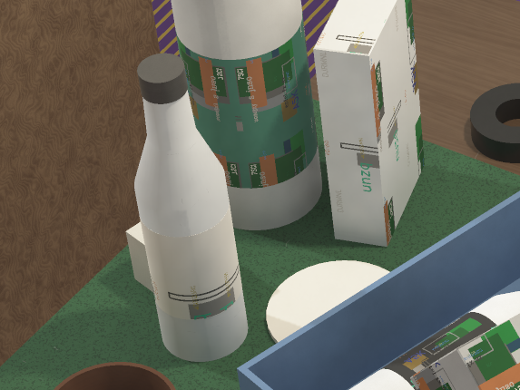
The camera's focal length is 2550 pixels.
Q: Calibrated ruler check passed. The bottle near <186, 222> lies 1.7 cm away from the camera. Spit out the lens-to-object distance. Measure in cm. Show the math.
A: 1.7 cm can't be right, so I'll go by the picture.
Actual span ≈ 5.9 cm
Edge pixels: (139, 214), (228, 200)
Apparent span = √((228 − 139)² + (214 − 200)²) = 90 px
Distance = focal length × actual span / apparent span = 2550 × 5.9 / 90 = 167.2 cm
